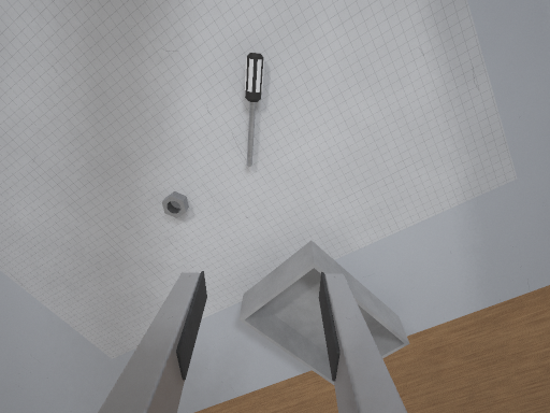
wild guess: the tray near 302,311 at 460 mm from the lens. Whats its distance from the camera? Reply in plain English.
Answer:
Approximately 451 mm.
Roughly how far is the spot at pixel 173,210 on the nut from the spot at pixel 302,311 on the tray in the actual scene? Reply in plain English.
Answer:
It's about 232 mm.
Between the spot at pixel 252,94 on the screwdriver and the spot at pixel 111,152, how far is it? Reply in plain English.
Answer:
Approximately 177 mm.
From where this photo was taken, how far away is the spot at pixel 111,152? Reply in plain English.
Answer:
Its depth is about 350 mm.
